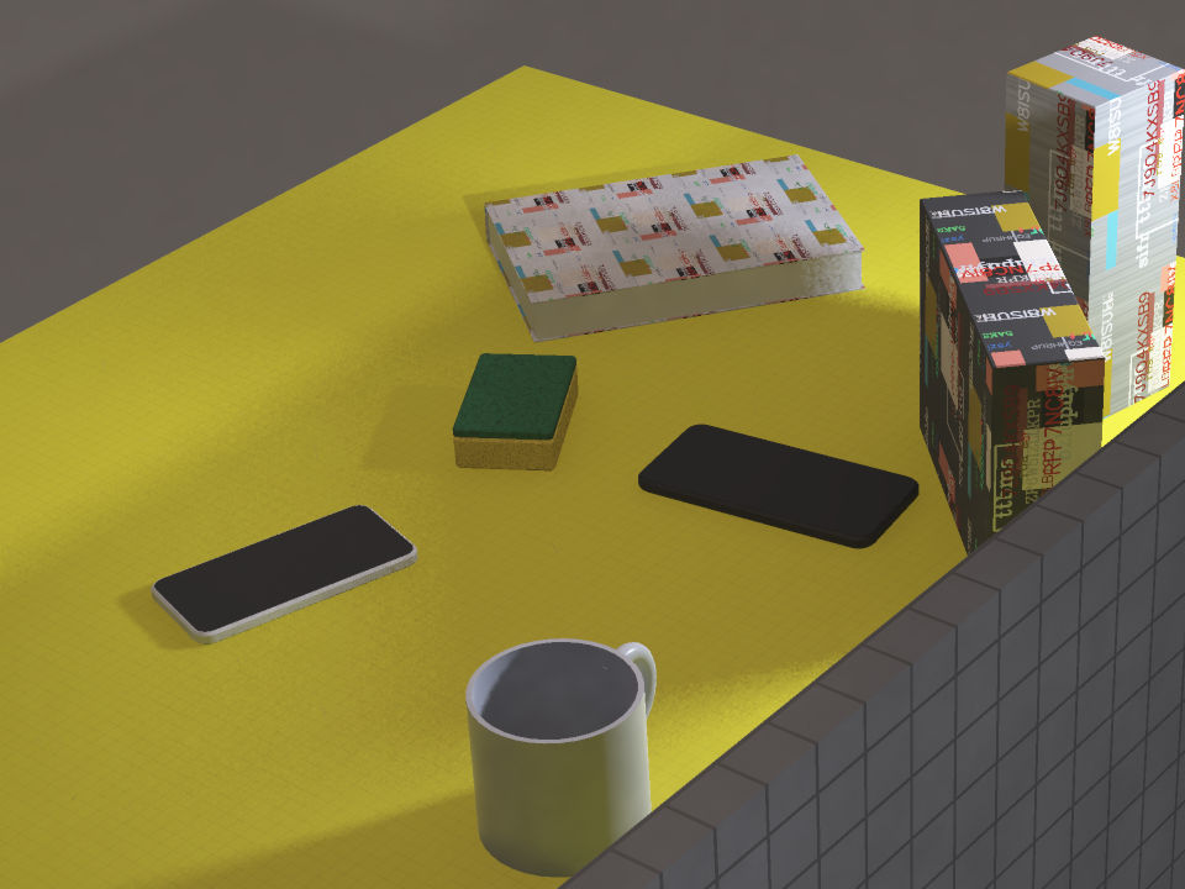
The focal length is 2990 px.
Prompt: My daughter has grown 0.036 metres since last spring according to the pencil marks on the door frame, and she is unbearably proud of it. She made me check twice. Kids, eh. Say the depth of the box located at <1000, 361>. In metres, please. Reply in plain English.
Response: Approximately 1.6 metres.

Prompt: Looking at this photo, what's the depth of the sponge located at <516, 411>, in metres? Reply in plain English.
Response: It's about 1.8 metres away.

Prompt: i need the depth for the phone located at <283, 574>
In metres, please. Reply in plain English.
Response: 1.7 metres, roughly.

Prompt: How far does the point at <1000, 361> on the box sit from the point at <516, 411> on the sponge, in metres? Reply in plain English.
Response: ~0.4 metres

